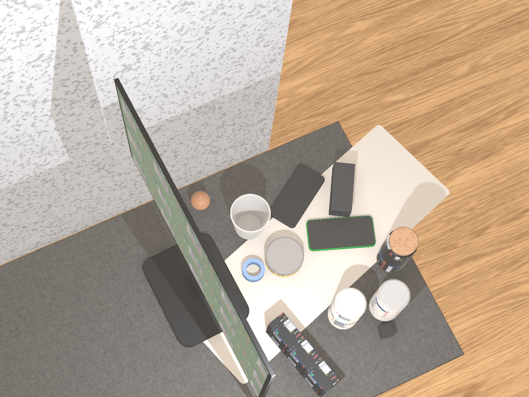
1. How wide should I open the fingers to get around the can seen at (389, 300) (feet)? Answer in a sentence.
In reality, the can seen at (389, 300) is 0.2 feet wide.
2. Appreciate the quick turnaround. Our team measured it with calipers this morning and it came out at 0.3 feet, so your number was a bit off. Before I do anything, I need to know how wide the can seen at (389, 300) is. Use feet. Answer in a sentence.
The can seen at (389, 300) measures 0.3 feet across.
